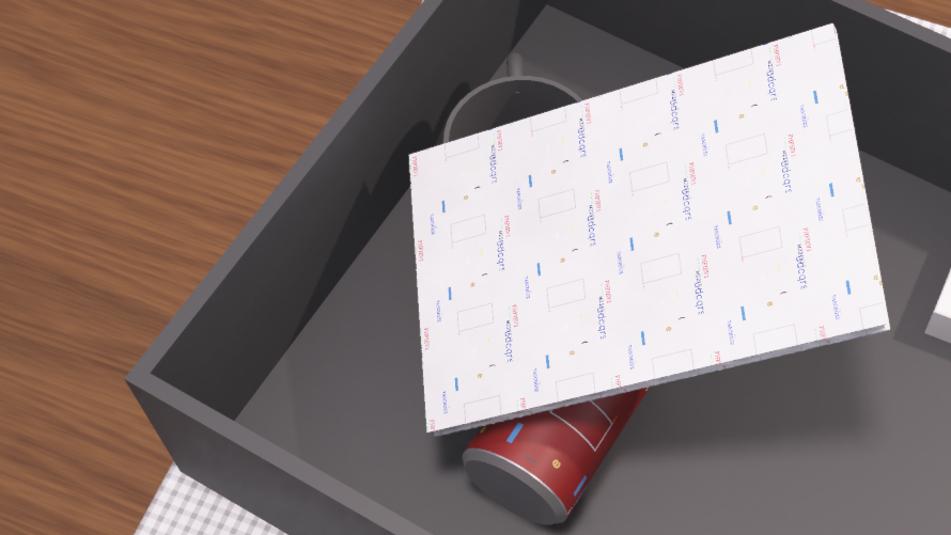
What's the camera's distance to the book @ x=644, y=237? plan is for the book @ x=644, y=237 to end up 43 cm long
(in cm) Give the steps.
True size ~ 24.4 cm
Endpoints: (417, 281), (861, 176)
Apparent size = sqrt((861 - 417)**2 + (281 - 176)**2) = 456 px
Focal length ~ 1530 px
Depth = focal length * true size / apparent size = 1530 * 24.4 / 456 = 81.9 cm
